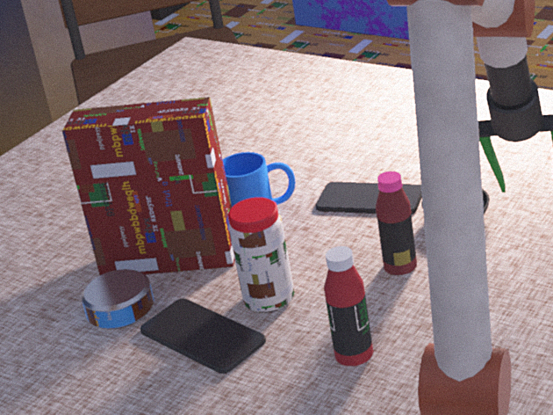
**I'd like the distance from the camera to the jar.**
1.41 m

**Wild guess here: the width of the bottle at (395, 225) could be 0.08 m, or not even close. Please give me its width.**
0.04 m

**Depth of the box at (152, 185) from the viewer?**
1.5 m

